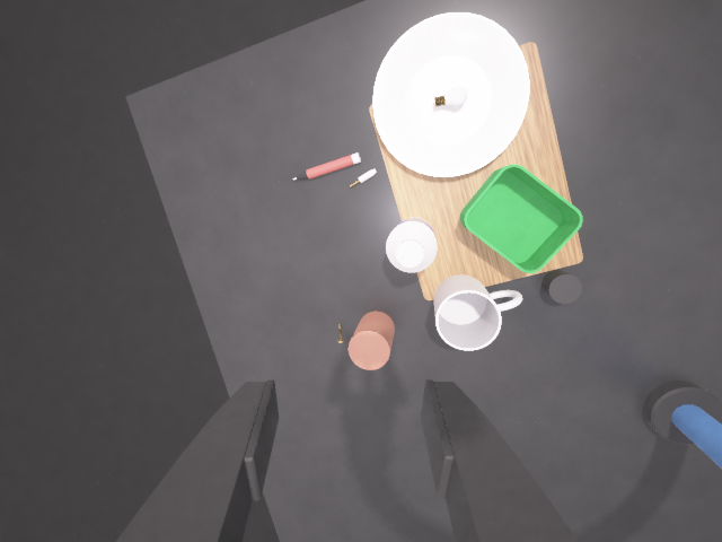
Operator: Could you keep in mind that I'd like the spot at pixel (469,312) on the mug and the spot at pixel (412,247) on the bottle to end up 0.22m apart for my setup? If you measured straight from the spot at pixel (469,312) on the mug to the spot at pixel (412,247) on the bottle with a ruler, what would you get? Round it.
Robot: Approx. 0.21m
